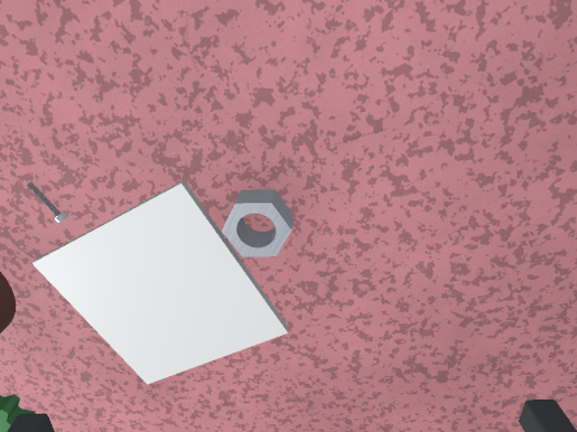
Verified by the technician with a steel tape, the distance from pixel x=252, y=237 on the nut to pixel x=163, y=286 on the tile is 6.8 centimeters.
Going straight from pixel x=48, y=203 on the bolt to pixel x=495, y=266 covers 24.9 centimeters.
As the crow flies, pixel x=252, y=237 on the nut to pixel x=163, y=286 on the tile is 6.8 centimeters.
